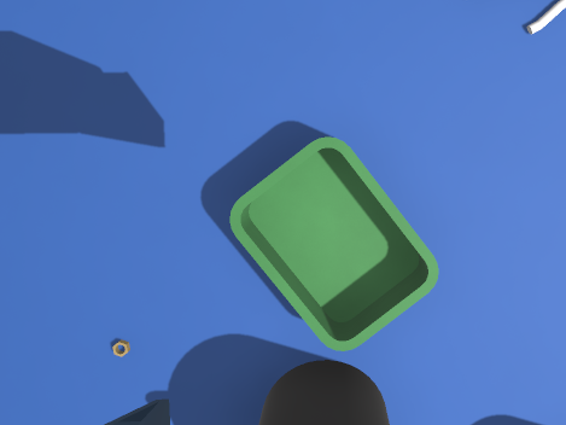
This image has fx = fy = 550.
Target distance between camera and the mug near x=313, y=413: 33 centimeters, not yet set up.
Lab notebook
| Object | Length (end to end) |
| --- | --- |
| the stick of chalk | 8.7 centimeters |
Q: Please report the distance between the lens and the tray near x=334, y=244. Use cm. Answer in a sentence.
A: The camera sees the tray near x=334, y=244 at a depth of 38.4 centimeters.
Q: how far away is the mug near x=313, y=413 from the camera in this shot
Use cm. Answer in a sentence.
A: The camera is separated from the mug near x=313, y=413 by 32.5 centimeters.
